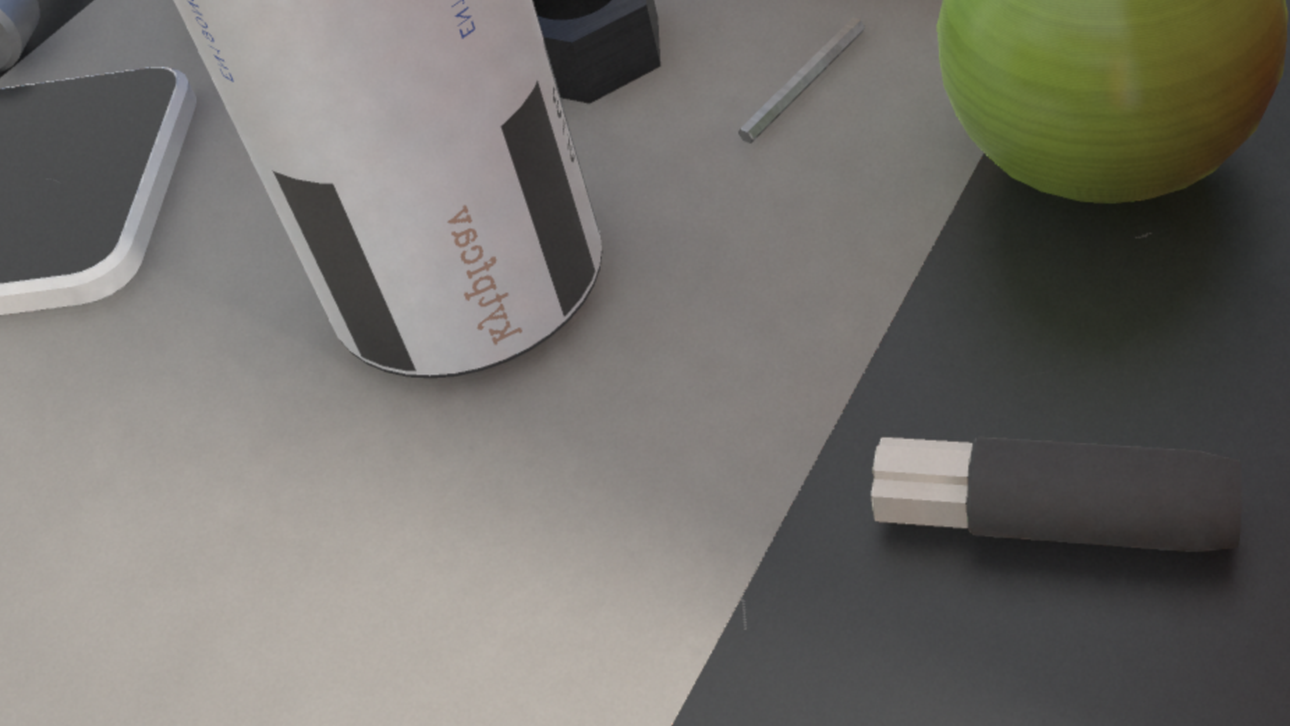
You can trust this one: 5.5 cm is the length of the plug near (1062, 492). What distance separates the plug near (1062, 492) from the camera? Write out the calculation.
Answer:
Real span = 5.5 cm (as stated)
Endpoints: (874, 481), (1240, 503)
Apparent span = √((1240 − 874)² + (503 − 481)²) = 367 px
Focal length ≈ 1560 px
Distance from the camera = focal length × real span ÷ apparent span = 1560 × 5.5 ÷ 367 = 23.4 cm
